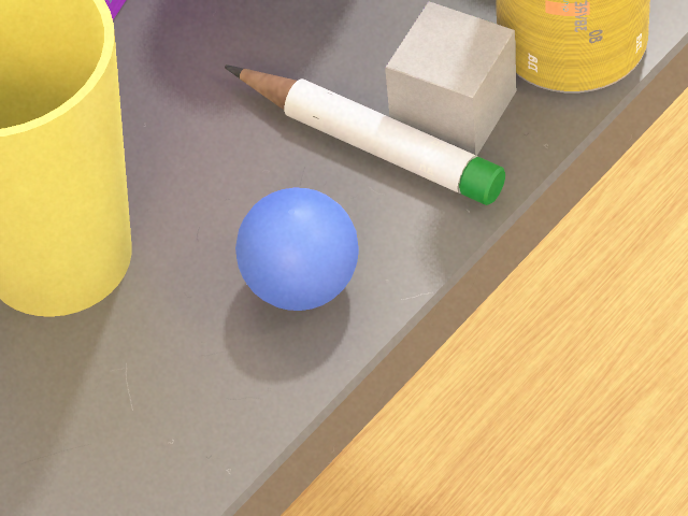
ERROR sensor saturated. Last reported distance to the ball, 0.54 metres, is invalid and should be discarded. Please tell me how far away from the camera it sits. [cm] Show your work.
Actual size ≈ 3.9 cm
Edges: (253, 292), (340, 205)
Apparent size = √((340 − 253)² + (292 − 205)²) = 123 px
Focal length ≈ 2310 px
Distance from the camera = focal length × actual size ÷ apparent size = 2310 × 3.9 ÷ 123 = 73.2 cm
